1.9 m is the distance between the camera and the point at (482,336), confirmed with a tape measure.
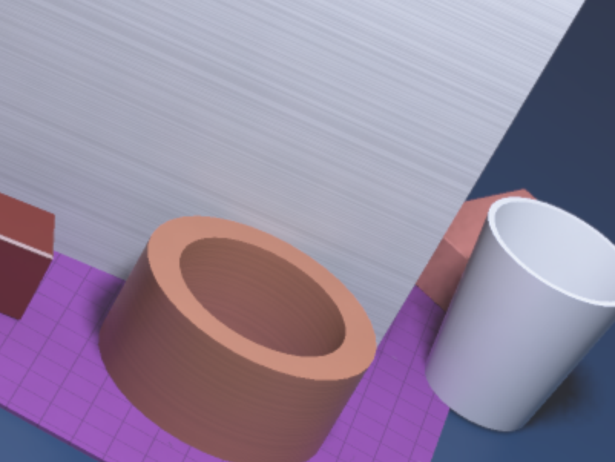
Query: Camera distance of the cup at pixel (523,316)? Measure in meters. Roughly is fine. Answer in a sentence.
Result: That's 1.9 m.
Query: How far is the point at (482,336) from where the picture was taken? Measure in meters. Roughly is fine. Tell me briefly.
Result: 1.9 m from the camera.
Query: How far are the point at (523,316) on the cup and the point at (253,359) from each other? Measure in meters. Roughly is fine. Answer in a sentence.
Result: I get 0.2 m.
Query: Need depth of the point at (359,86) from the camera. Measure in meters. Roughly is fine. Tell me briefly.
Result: 1.8 m from the camera.
